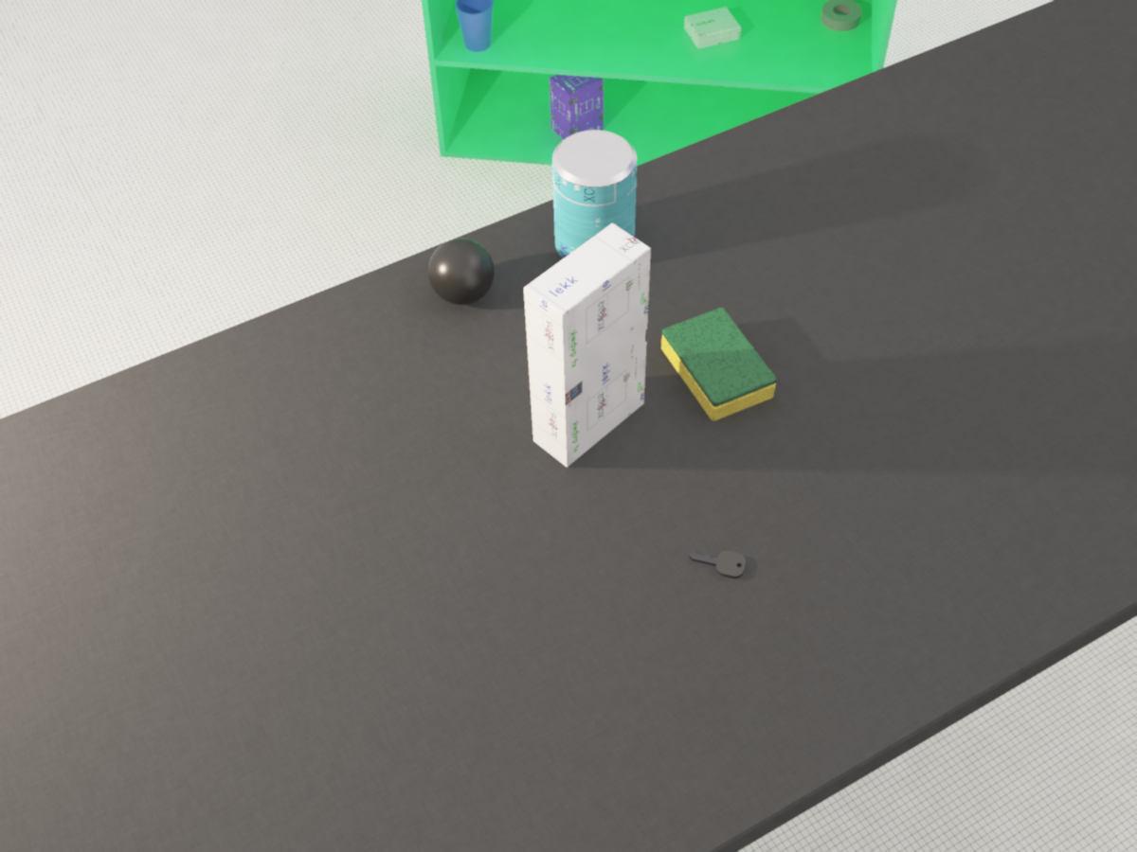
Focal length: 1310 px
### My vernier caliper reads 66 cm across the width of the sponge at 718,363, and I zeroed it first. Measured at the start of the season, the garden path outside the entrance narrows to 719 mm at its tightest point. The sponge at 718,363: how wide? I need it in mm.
66 cm can't be right. It looks like about 66 mm.

